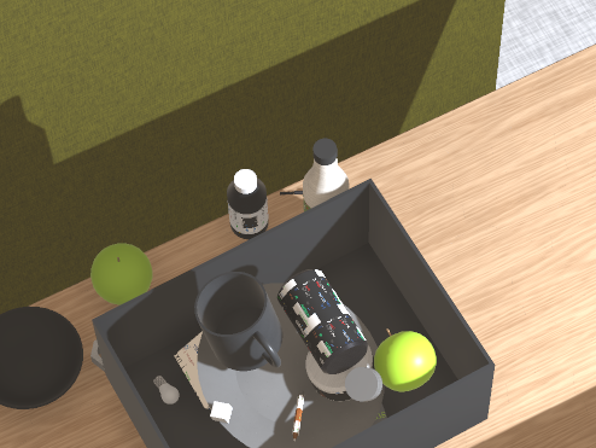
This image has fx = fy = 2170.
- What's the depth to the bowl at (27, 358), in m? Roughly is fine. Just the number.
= 2.8
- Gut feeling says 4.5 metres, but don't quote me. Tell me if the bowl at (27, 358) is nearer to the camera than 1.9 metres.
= nope
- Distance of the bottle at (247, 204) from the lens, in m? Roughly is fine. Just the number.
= 2.8
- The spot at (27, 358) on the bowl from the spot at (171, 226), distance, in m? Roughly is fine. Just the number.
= 0.8
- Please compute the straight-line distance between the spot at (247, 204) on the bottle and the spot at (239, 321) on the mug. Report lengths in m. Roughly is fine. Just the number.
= 0.2
